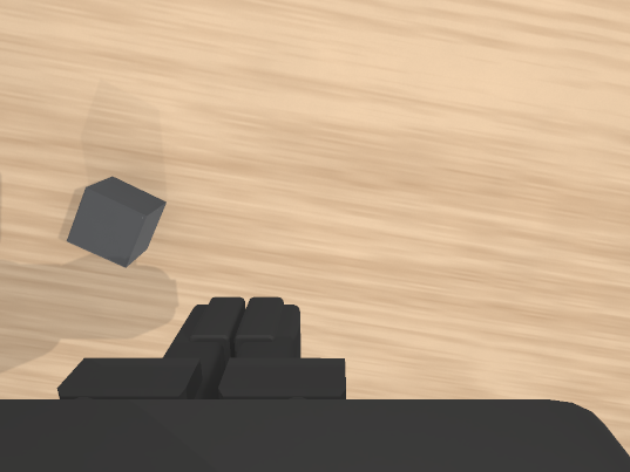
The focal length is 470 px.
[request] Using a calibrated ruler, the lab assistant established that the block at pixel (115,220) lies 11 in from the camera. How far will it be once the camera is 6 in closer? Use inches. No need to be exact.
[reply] 5
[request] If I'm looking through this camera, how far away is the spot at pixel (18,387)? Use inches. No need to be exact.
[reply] 14
